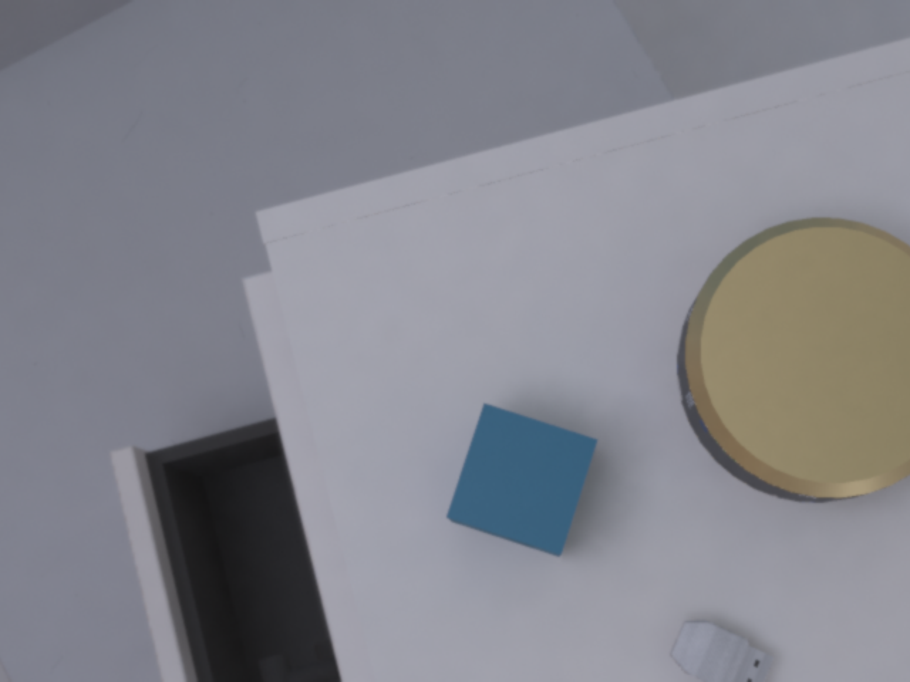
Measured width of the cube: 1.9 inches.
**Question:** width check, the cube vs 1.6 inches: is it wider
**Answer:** Yes

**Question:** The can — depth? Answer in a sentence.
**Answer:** The distance between the lens and the can is 23.1 inches.

